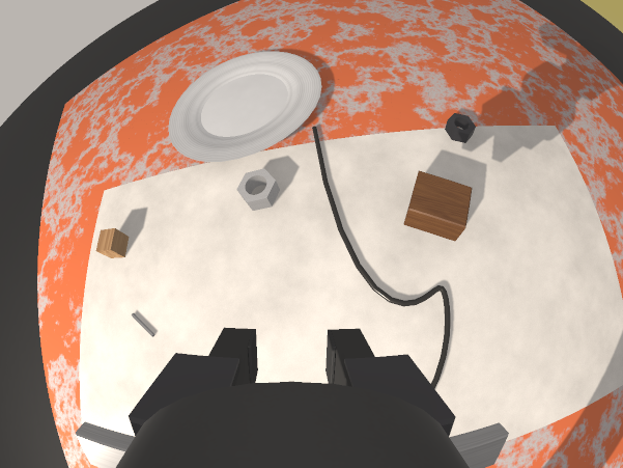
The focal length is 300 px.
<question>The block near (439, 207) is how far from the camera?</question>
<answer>around 25.3 cm</answer>
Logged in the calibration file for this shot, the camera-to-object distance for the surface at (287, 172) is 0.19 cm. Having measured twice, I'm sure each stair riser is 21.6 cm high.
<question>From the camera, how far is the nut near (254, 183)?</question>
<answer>around 32.7 cm</answer>
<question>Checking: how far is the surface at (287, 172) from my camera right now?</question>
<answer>Roughly 33.5 cm. The 0.19 cm figure must have the wrong number or unit.</answer>
